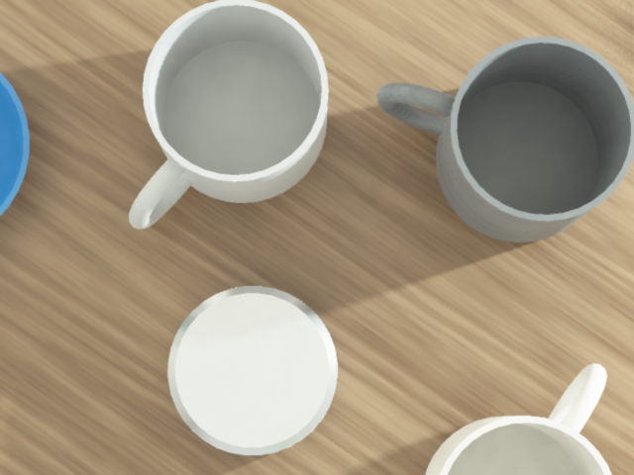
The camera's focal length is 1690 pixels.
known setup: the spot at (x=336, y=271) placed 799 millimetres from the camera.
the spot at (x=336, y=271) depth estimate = 799 millimetres.
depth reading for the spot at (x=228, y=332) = 764 millimetres.
